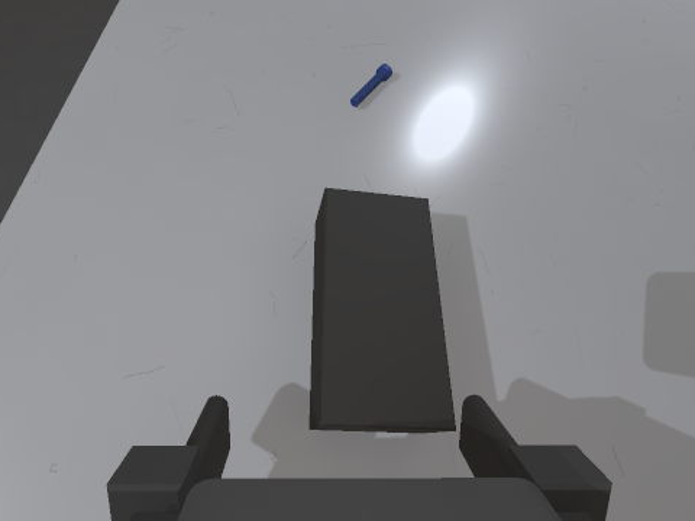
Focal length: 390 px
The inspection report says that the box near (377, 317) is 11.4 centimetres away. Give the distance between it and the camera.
11.4 centimetres
